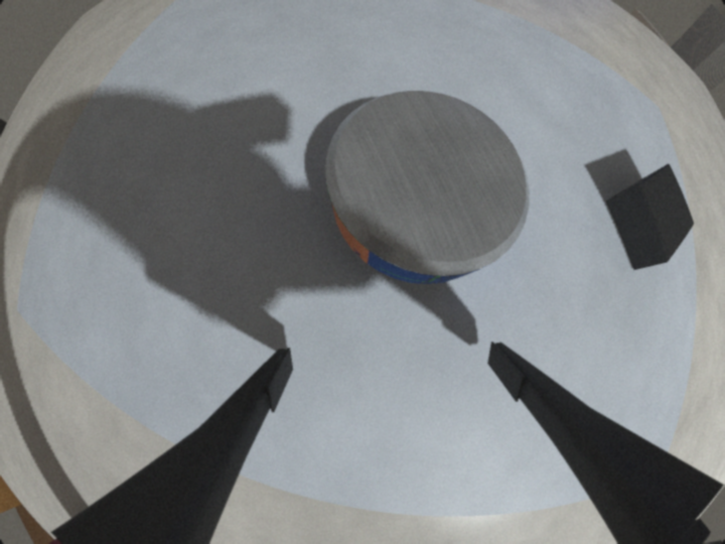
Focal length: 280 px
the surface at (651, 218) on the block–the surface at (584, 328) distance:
8.2 cm
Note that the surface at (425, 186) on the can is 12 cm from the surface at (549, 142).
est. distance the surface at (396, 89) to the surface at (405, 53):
4 cm
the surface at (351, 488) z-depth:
10.9 cm
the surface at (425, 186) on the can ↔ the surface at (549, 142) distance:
12 cm
